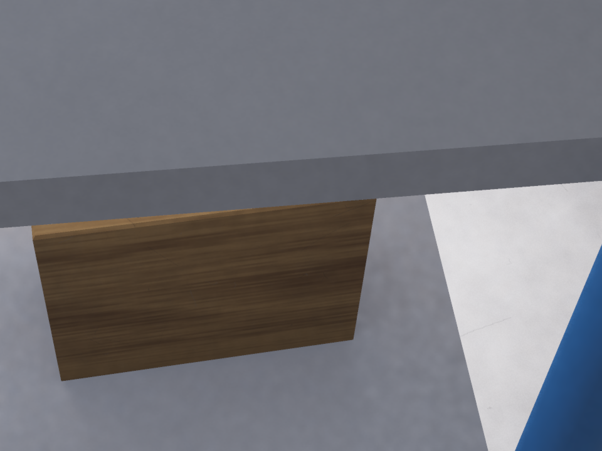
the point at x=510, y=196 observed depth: 906 mm.
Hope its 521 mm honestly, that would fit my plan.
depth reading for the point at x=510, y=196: 906 mm.
